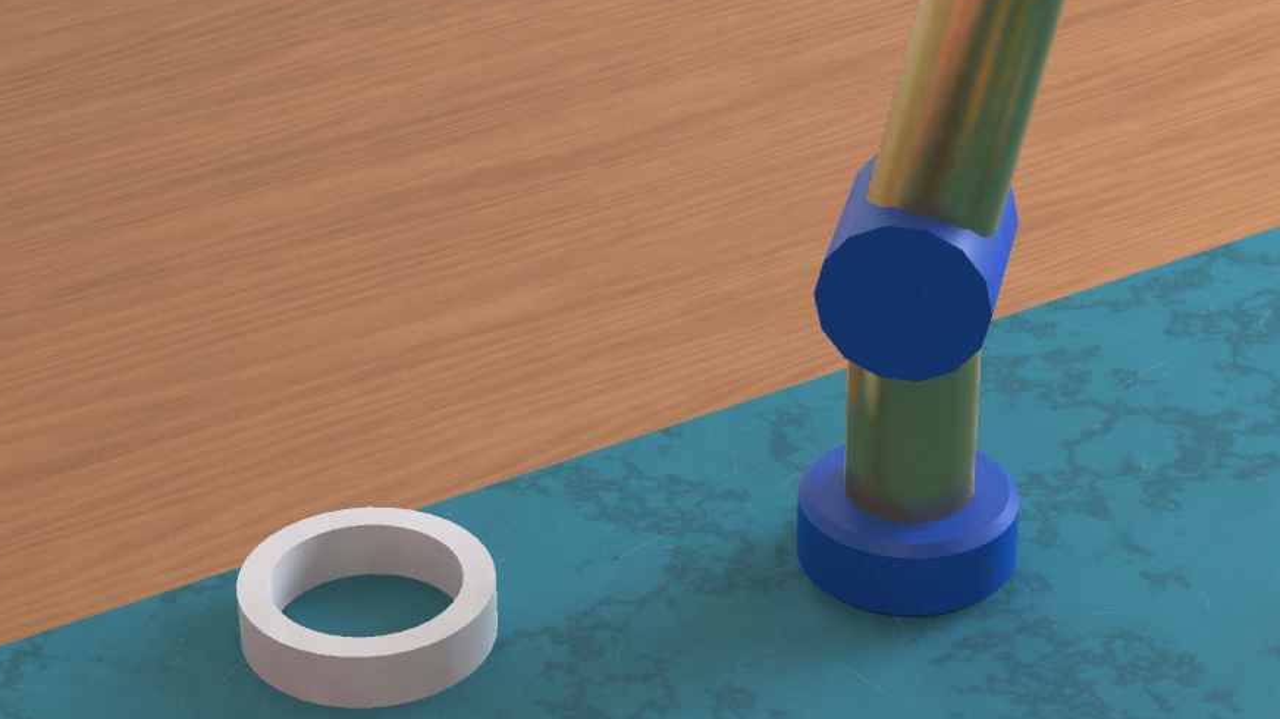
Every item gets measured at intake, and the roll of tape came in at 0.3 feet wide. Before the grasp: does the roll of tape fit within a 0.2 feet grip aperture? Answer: No.
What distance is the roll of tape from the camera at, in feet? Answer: 3.7 feet.
